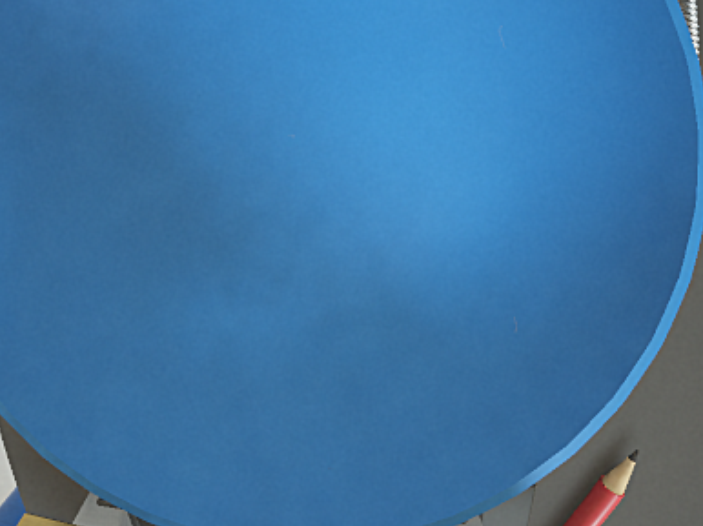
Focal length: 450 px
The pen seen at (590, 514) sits 102 millimeters from the camera.
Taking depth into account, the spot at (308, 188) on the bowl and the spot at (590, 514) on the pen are 116 millimeters apart.
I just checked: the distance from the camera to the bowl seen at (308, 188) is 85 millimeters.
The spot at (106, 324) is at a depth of 84 millimeters.
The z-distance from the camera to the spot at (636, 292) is 69 millimeters.
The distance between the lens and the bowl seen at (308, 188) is 85 millimeters.
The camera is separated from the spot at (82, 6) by 68 millimeters.
